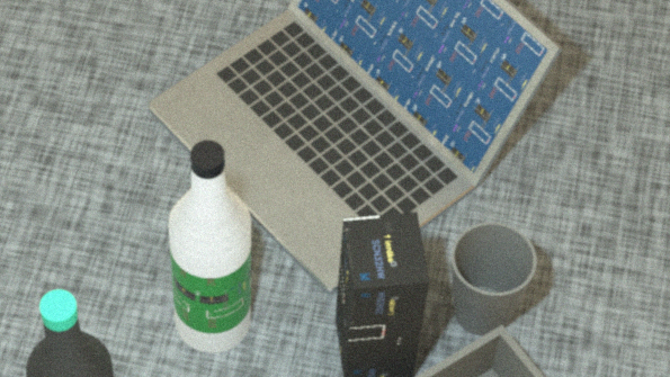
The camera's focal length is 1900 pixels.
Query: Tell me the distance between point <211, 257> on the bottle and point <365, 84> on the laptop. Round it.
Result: 0.4 meters.
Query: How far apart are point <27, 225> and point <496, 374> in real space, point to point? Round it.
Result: 0.5 meters.
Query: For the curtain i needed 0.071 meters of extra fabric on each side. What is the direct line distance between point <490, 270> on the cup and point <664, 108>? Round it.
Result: 0.3 meters.
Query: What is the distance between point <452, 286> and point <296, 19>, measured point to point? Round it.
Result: 0.4 meters.
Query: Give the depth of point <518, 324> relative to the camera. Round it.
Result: 1.9 meters.
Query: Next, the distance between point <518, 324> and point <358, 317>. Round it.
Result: 0.2 meters.
